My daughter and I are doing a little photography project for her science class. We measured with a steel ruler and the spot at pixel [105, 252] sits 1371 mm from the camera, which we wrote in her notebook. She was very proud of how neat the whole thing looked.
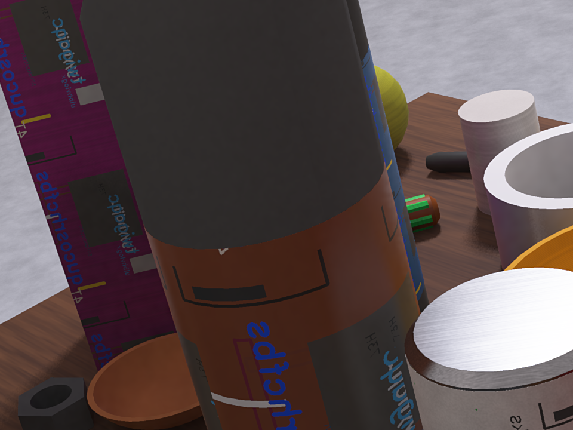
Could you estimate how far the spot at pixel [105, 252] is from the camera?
1371 mm
